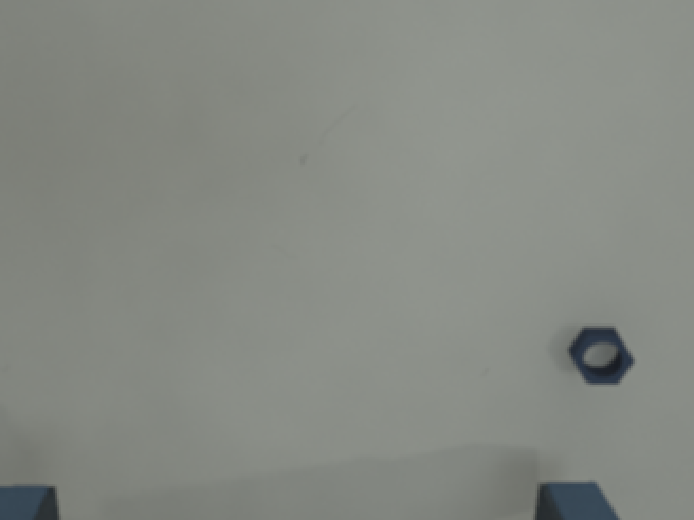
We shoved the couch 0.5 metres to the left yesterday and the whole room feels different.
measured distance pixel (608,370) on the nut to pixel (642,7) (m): 0.066
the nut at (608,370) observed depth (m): 0.139
